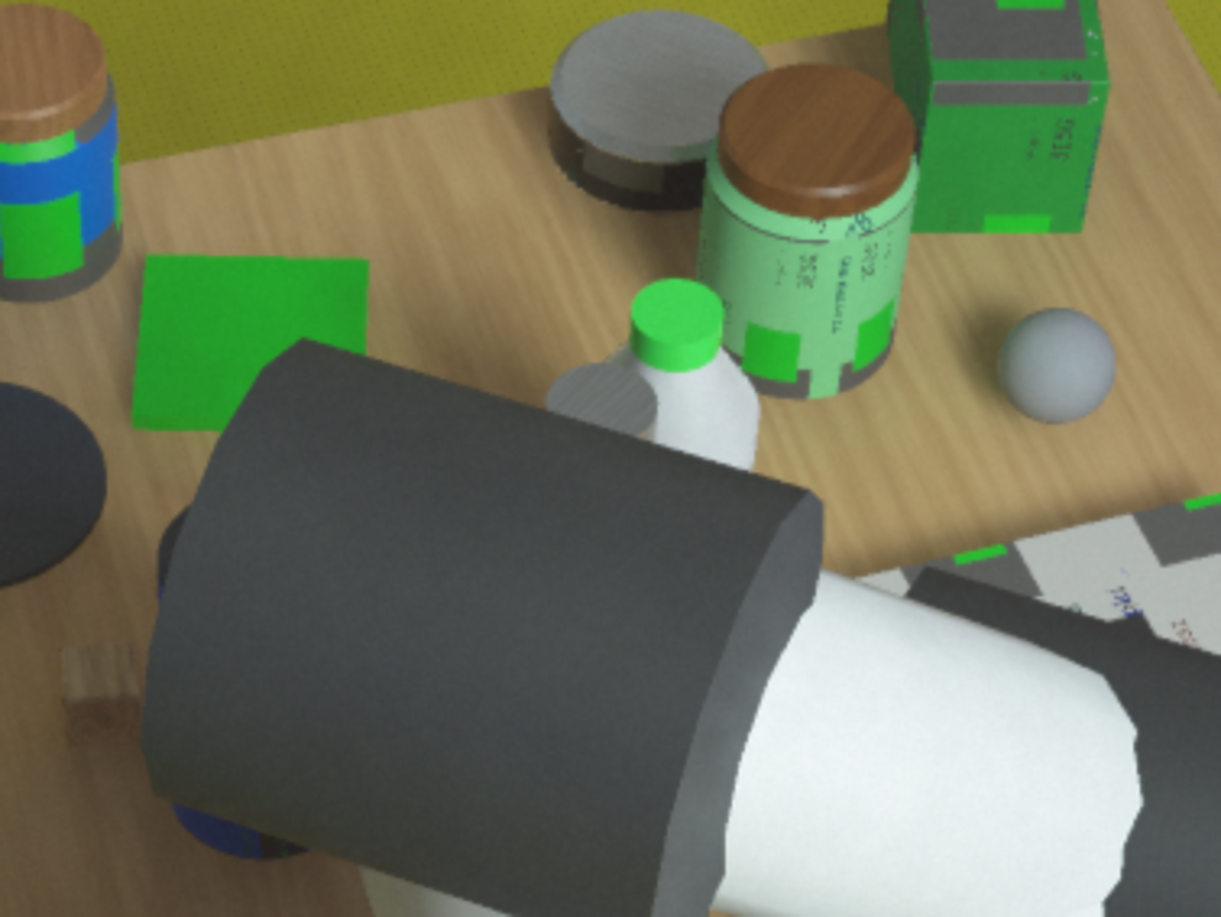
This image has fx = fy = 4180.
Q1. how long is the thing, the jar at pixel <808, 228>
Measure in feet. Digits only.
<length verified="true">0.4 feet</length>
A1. 0.4

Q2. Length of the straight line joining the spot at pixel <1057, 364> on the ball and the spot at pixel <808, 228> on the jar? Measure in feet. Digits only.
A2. 0.4

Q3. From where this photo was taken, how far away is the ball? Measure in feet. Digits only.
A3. 5

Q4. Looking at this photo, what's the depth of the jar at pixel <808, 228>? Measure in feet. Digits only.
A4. 4.9

